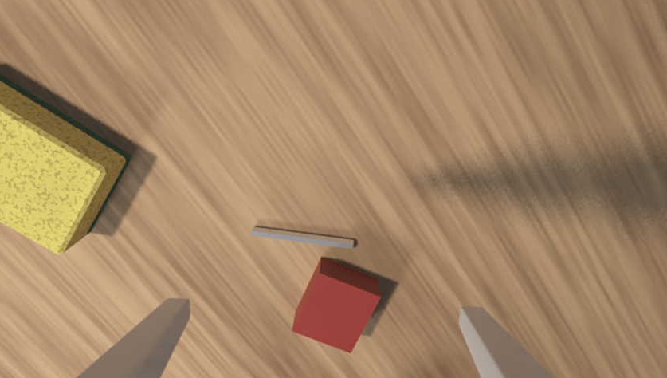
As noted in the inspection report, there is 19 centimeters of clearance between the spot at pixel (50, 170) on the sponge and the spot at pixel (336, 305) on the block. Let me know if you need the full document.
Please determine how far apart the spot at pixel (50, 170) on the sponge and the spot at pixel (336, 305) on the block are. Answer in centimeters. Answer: Straight line: 19 centimeters.
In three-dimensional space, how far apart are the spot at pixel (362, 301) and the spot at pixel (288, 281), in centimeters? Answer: Straight line: 6 centimeters.
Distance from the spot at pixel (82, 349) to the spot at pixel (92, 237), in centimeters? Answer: Straight line: 10 centimeters.
